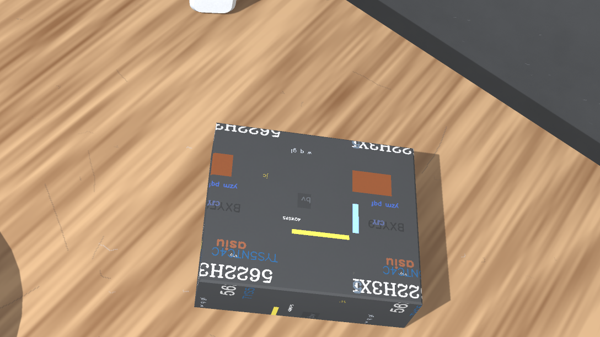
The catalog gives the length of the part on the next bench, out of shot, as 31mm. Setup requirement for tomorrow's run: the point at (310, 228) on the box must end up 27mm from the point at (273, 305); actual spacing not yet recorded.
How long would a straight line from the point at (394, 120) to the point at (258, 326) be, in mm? 129mm
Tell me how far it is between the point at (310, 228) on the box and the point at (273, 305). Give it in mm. 34mm
